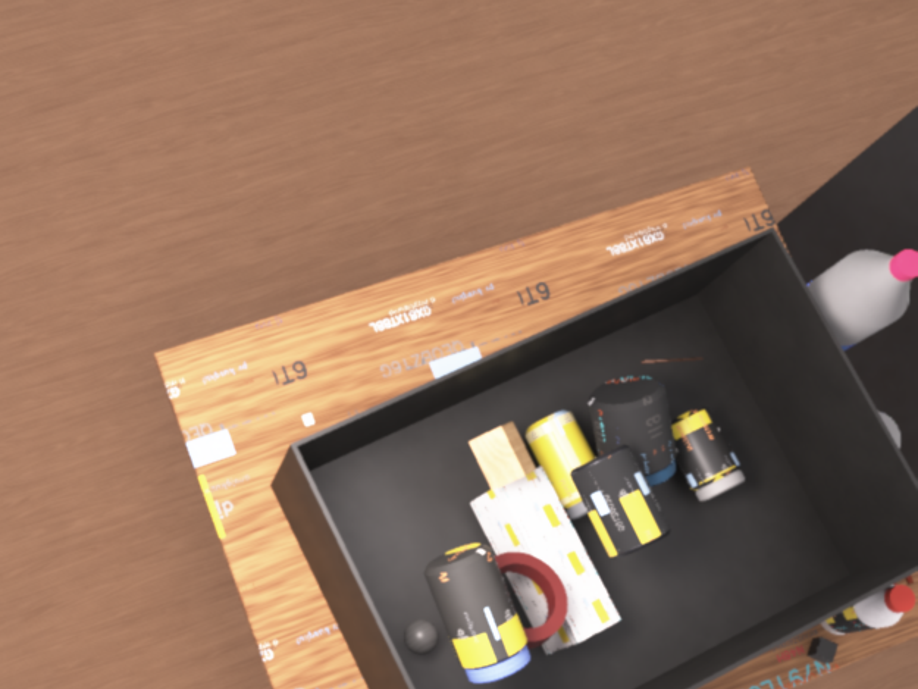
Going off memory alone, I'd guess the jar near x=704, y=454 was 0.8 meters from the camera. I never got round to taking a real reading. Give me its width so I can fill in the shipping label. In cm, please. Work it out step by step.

Depth ~ 165.3 cm
Edge pixels: (678, 465), (726, 441)
Apparent span = sqrt((726 - 678)**2 + (465 - 441)**2) = 54 px
Focal length ~ 1400 px
True span = depth * apparent span / focal length = 165.3 * 54 / 1400 = 6.4 cm
